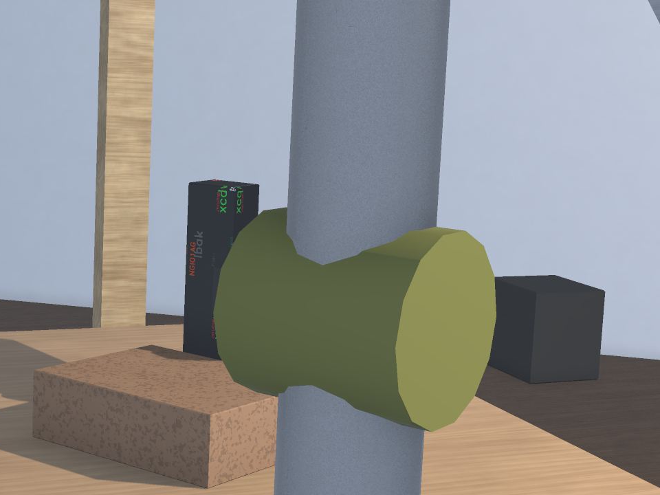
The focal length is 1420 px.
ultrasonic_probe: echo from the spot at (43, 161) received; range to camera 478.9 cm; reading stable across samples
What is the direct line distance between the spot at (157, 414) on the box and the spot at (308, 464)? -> Straight line: 31.5 cm.
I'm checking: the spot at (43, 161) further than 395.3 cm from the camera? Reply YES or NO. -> YES
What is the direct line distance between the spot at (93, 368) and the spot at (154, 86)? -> It comes to 369.5 cm.
